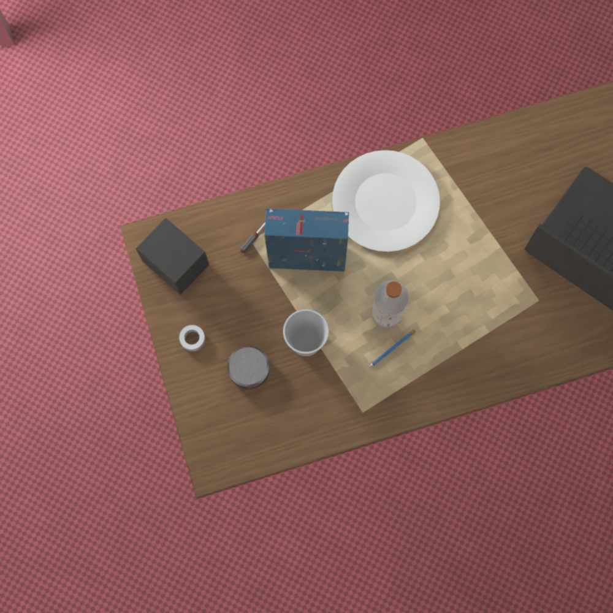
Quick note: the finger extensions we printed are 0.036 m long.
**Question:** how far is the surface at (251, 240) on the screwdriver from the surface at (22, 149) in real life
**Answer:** 1.1 m

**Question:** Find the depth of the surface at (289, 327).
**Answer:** 2.1 m

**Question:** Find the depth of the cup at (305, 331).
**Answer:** 2.2 m

